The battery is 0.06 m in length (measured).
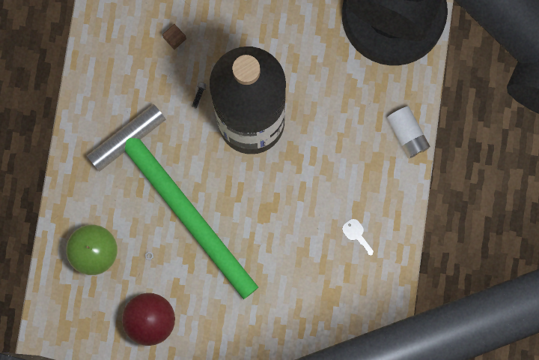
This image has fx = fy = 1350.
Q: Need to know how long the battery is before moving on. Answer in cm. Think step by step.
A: Actual size = 6.0 cm, as given
Answer: 6.0 cm
